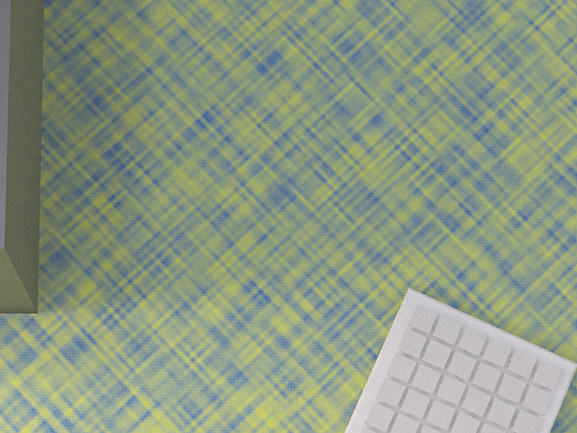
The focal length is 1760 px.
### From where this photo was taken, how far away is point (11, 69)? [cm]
Roughly 106.7 centimeters.

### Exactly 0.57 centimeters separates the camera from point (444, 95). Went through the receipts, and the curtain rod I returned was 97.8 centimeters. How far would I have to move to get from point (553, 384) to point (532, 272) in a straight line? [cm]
That's roughly 8.5 centimeters.

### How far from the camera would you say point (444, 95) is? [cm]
That 0.57 centimeters doesn't fit this picture. I'd estimate 129.6 centimeters.

